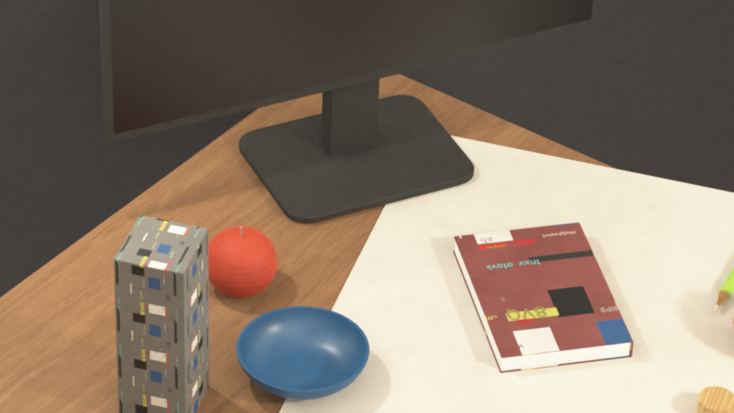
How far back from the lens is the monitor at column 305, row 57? 9.9 ft
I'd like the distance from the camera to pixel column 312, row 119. 10.5 ft
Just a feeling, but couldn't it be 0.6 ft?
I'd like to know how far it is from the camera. 10.5 ft
